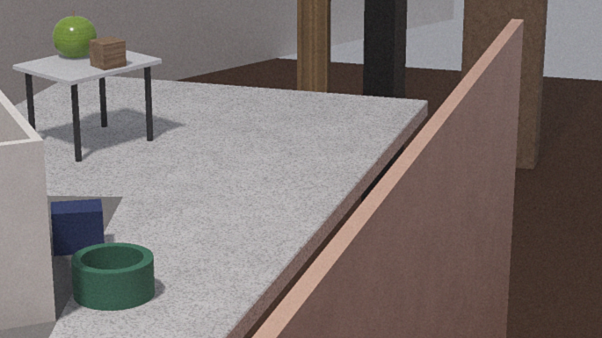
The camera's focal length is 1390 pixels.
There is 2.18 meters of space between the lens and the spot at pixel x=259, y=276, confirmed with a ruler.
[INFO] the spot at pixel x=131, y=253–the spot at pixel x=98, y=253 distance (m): 0.05
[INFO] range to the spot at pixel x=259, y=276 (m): 2.18
